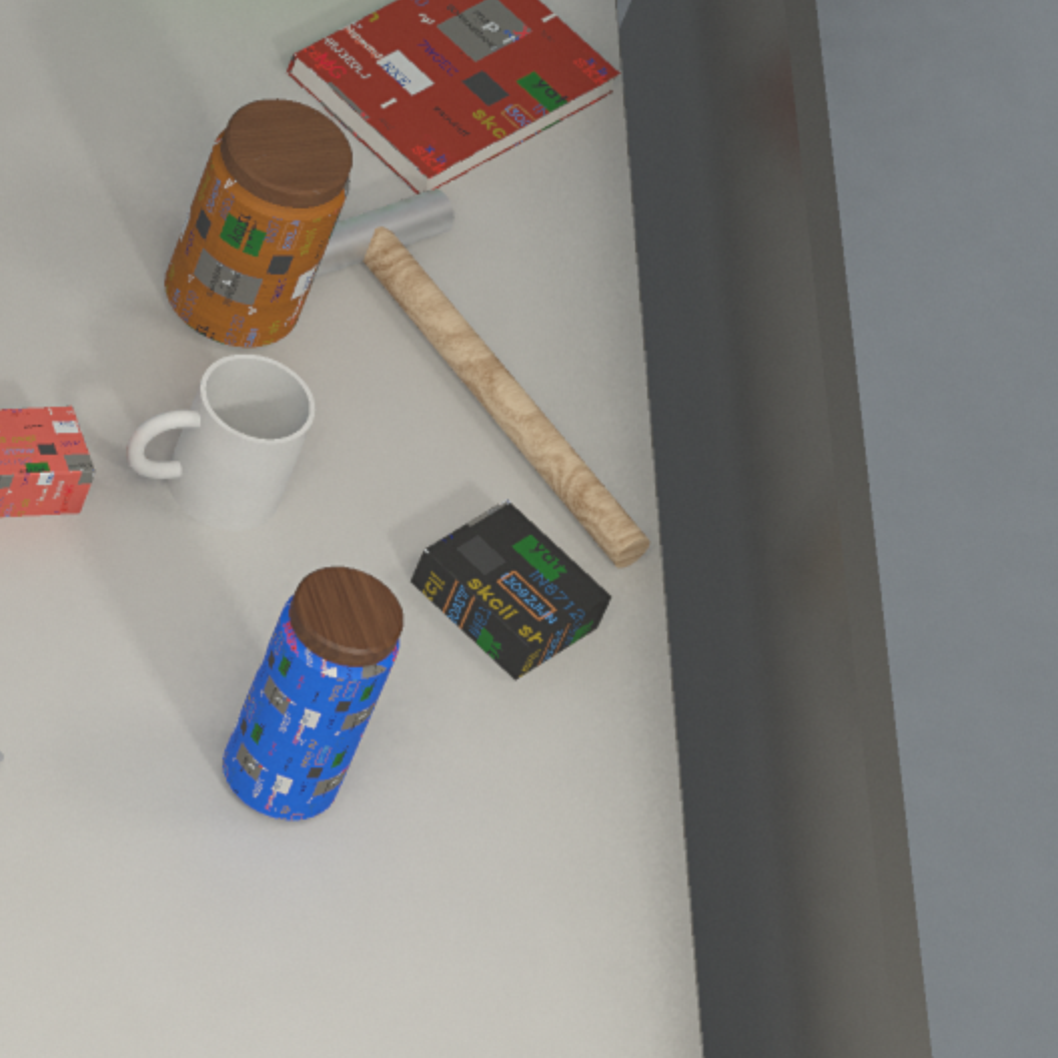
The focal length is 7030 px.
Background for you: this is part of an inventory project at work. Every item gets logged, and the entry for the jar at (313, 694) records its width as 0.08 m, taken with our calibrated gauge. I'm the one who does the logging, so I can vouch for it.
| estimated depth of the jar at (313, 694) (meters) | 4.66 |
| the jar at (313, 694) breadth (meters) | 0.08 |
